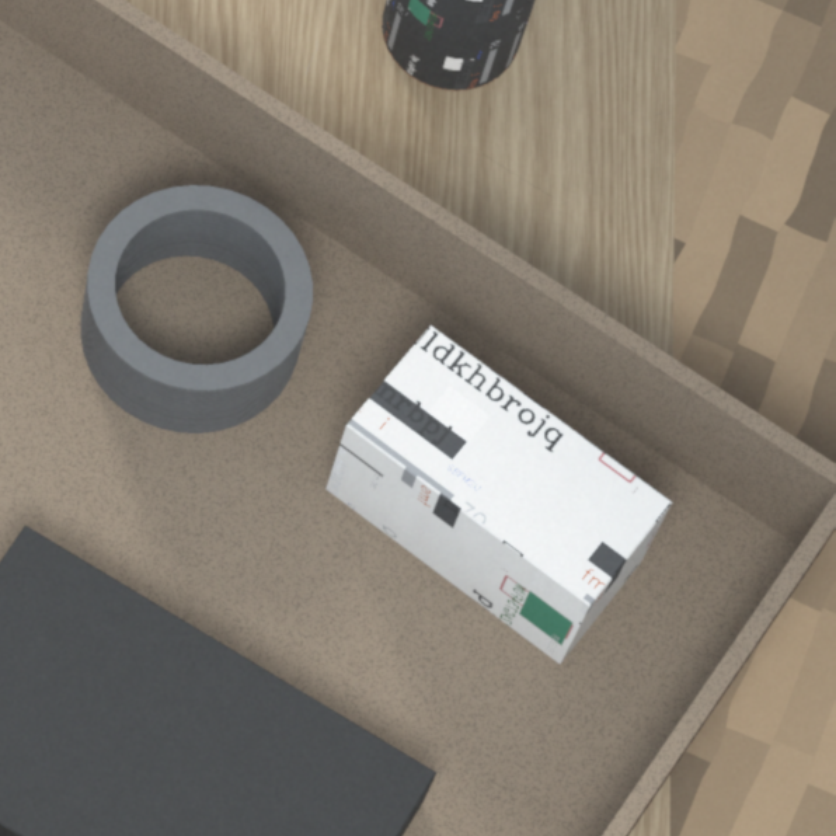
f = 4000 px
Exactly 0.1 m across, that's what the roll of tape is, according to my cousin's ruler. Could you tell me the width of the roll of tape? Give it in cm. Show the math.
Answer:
Physical span = 10.0 cm (given)
There's nothing to calculate: the width is 10.0 cm.
